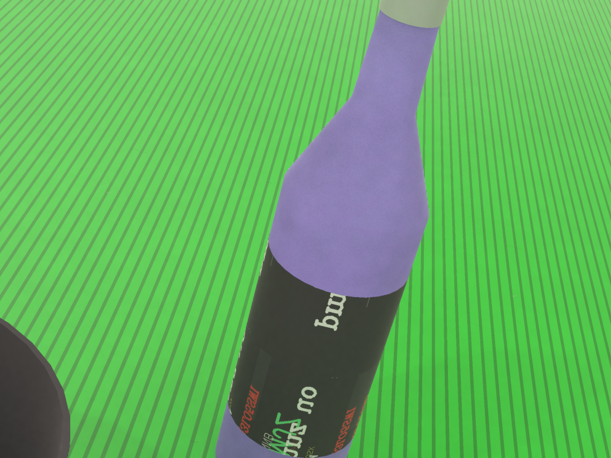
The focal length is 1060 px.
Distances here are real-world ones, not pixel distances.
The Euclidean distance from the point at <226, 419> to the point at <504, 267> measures 14.2 inches.
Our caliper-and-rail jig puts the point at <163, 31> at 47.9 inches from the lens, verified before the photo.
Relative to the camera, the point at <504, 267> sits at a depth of 37.1 inches.
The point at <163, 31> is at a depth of 47.9 inches.
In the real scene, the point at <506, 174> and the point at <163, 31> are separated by 16.7 inches, point to point.
